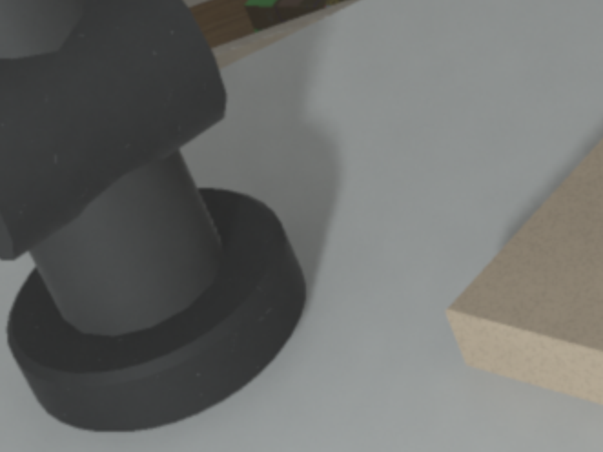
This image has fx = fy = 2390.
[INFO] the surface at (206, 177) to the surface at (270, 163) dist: 3.3 cm.
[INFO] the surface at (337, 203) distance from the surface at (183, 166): 11.4 cm.
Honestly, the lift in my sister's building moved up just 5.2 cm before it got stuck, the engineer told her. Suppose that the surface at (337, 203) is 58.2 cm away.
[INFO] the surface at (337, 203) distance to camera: 58.2 cm.
